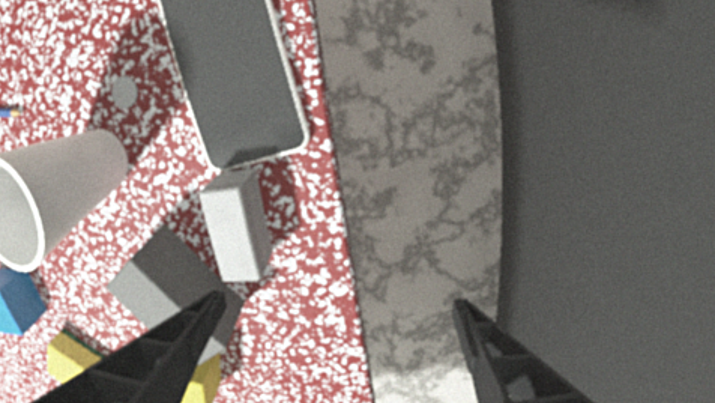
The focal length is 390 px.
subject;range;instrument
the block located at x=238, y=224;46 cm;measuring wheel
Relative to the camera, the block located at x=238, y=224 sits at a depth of 46 cm.
